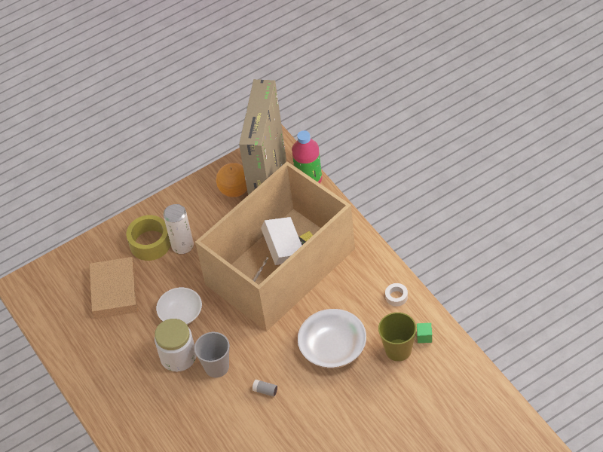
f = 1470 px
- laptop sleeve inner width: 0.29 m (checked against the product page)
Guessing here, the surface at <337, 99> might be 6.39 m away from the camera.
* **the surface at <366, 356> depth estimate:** 3.27 m
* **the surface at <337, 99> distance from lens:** 4.95 m
